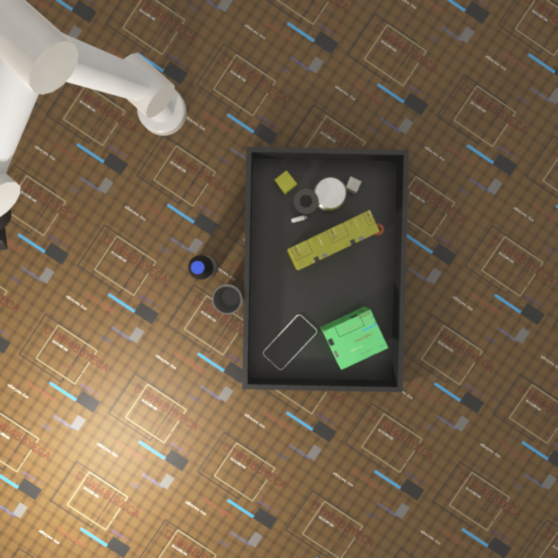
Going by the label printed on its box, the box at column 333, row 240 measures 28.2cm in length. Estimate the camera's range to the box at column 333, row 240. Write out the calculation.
Physical span = 28.2 cm (from the question)
Edge pixels: (291, 260), (374, 220)
Apparent span = sqrt((374 - 291)^2 + (260 - 220)^2) = 92 px
Focal length: about 500 px
Depth = focal length * physical span / apparent span = 500 * 28.2 / 92 = 153.3 cm
